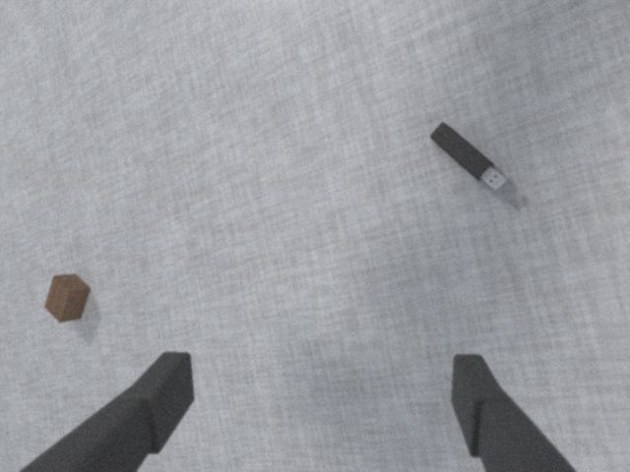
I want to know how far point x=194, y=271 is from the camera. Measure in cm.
36.4 centimeters
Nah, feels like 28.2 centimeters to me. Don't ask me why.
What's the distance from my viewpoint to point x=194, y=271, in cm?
36.4 centimeters
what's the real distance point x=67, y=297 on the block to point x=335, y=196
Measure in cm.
29.5 centimeters
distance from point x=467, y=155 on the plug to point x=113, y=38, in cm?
35.5 centimeters
